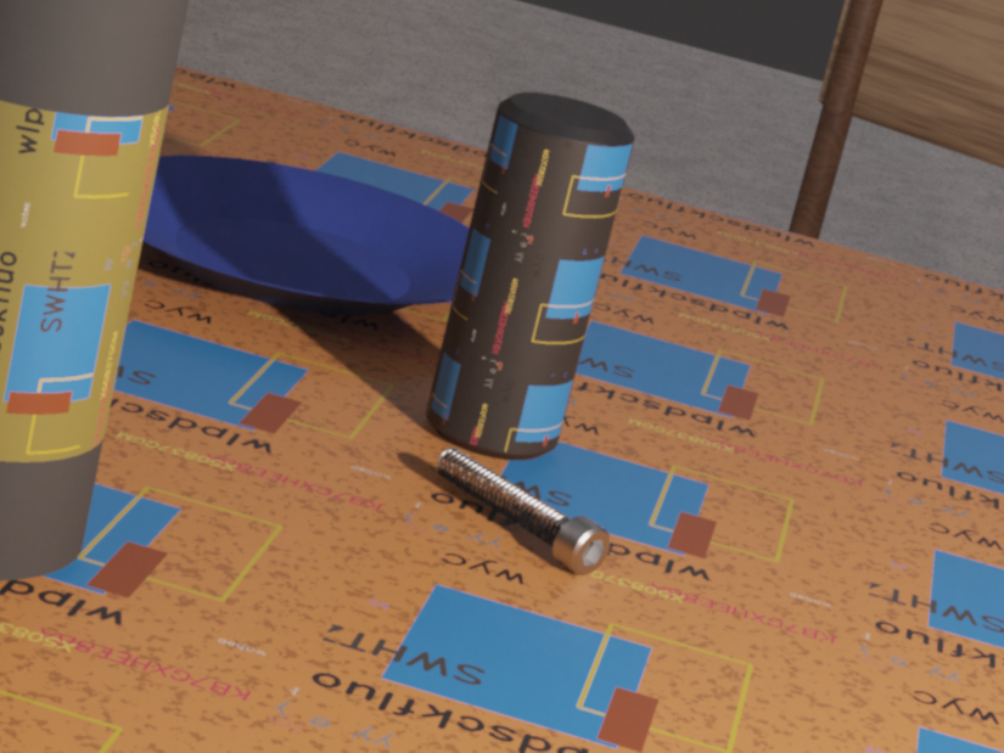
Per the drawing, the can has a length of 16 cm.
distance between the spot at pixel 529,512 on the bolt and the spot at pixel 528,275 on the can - 11.2 cm
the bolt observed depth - 105 cm
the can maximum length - 16 cm
